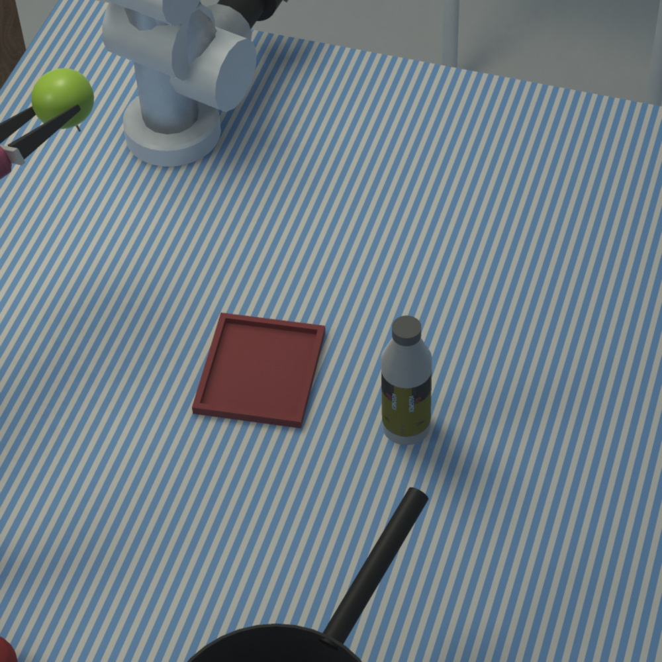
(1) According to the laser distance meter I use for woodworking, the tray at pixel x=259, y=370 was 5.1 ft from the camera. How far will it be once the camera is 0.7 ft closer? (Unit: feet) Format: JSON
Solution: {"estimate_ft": 4.4}
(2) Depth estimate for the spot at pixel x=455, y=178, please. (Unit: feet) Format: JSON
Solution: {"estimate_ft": 5.6}
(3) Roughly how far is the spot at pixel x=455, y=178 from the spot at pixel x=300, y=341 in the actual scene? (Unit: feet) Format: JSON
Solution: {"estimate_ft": 0.9}
